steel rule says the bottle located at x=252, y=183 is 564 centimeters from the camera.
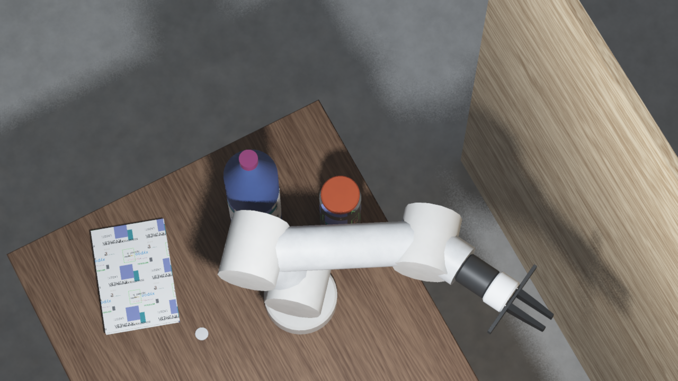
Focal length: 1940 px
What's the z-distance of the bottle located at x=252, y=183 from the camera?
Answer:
564 centimeters from the camera.
